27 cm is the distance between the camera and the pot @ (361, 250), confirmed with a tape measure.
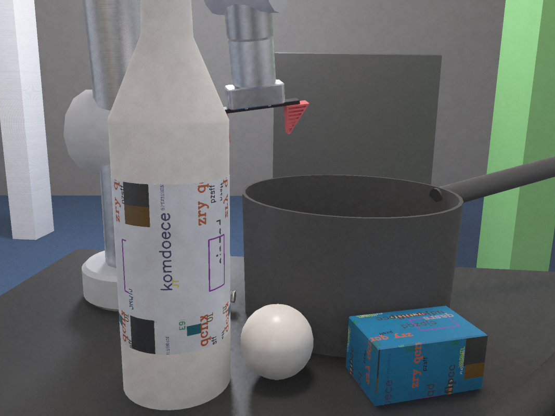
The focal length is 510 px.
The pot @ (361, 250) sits 27 cm from the camera.
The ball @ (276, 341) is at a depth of 24.6 cm.
